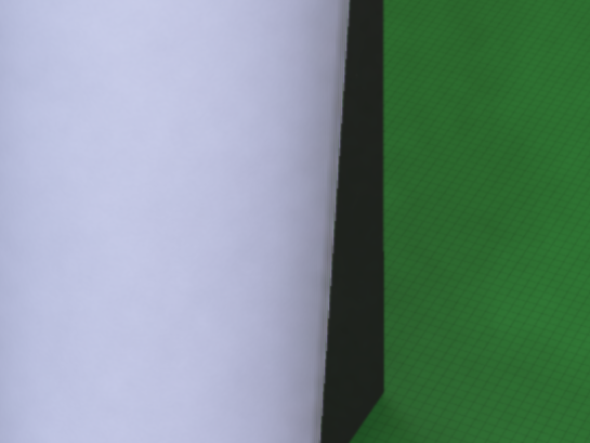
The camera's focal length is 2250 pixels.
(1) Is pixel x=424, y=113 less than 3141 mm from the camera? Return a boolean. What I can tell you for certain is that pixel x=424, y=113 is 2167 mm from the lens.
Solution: true
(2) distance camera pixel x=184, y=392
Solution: 303 mm
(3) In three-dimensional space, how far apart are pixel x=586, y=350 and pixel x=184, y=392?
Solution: 1616 mm
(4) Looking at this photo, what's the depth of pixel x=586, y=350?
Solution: 1895 mm
